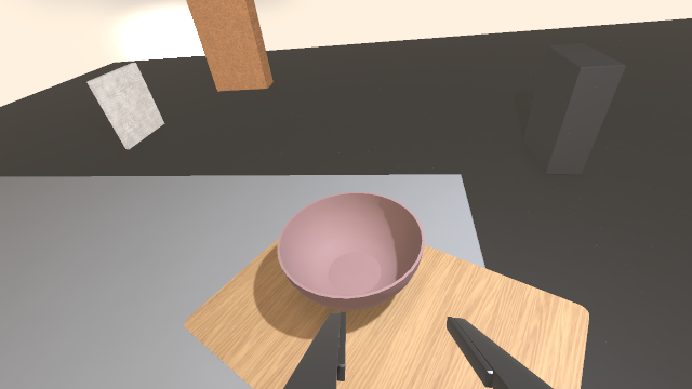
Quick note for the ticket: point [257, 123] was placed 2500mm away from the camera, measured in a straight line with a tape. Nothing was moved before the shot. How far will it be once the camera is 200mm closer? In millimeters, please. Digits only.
2300
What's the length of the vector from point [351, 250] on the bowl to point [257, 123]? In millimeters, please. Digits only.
2254
